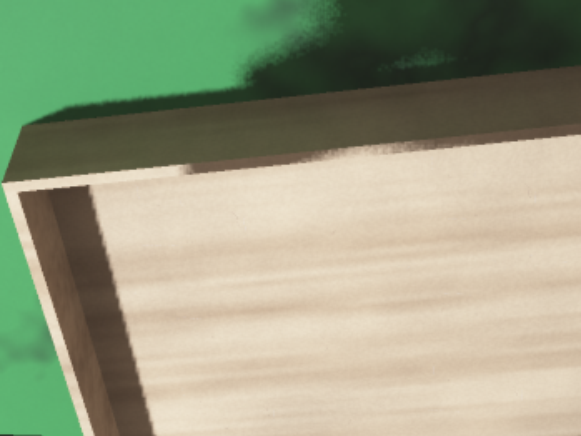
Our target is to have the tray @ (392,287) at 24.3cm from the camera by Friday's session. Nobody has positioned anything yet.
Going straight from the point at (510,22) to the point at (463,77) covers 1.3cm.
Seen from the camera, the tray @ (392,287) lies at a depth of 20.7cm.
